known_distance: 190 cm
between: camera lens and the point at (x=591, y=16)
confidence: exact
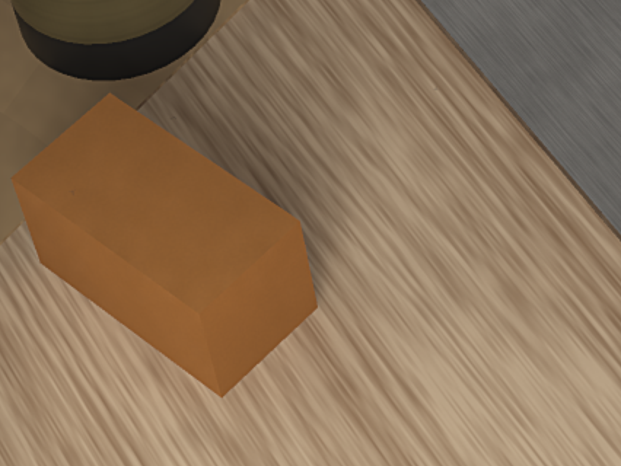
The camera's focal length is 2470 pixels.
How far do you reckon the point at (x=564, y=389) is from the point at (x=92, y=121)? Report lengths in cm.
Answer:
~17 cm
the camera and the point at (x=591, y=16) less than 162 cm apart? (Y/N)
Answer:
N
